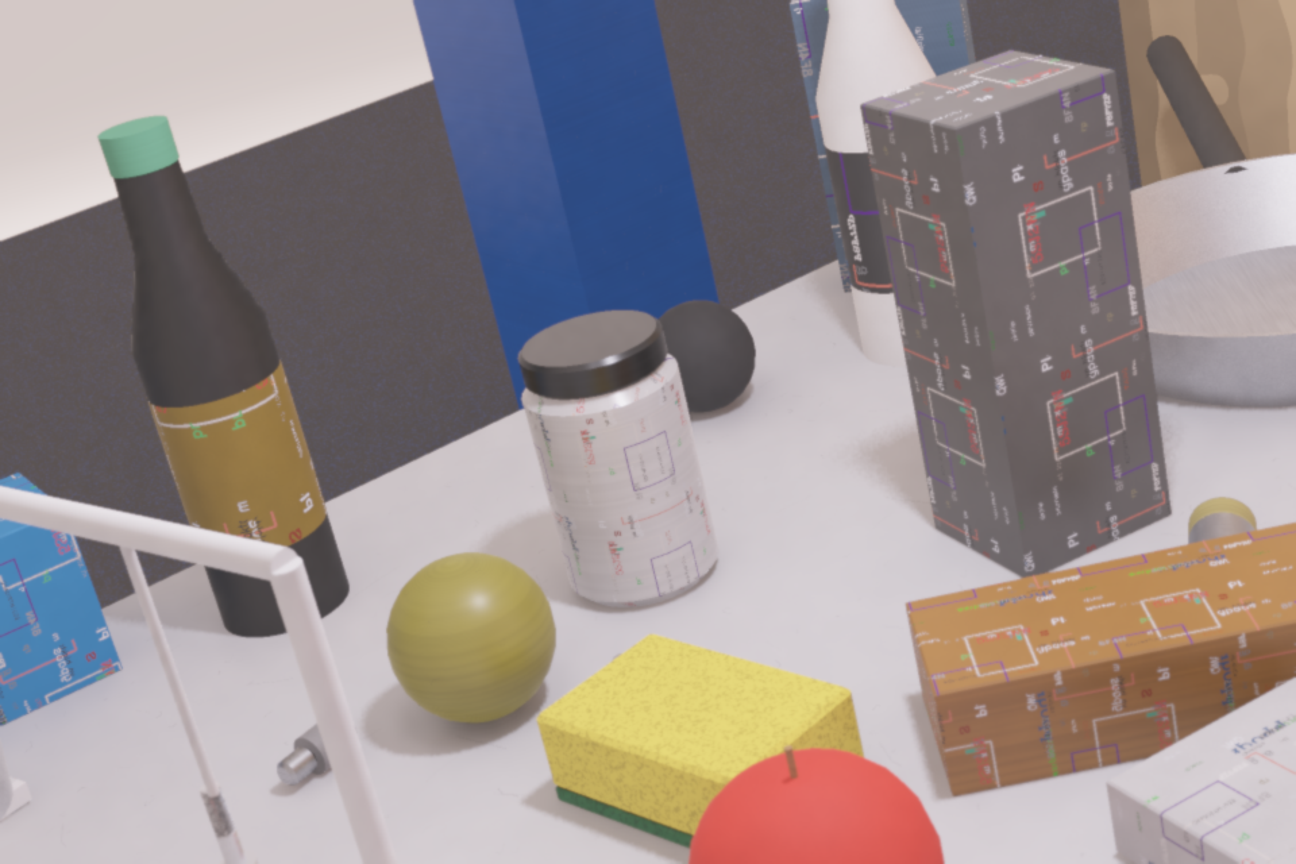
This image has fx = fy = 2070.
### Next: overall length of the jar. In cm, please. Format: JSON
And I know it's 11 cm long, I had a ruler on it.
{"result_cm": 11}

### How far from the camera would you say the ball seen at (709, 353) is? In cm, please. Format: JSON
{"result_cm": 90.4}

